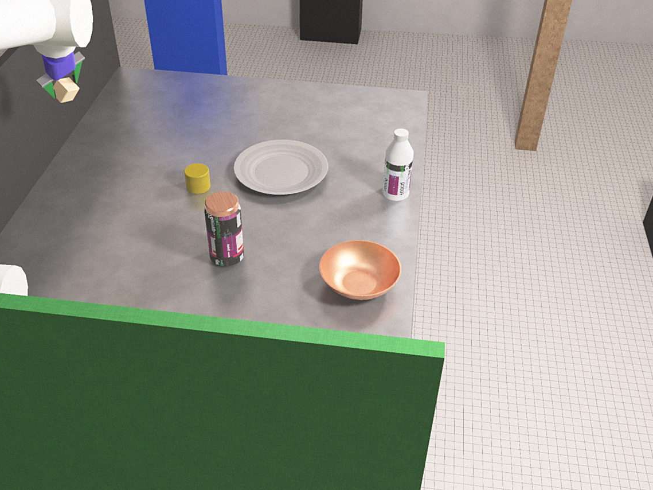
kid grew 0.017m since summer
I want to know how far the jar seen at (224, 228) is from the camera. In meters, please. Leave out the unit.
1.44

